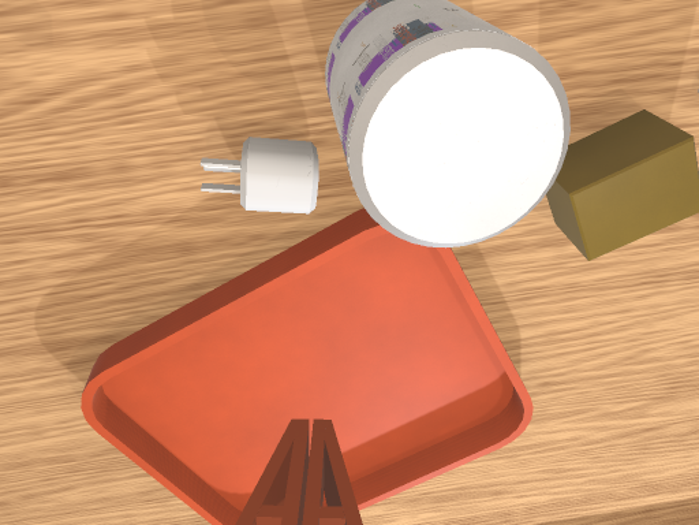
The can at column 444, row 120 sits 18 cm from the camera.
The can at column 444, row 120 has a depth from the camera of 18 cm.
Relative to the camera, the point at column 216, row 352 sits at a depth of 35.6 cm.
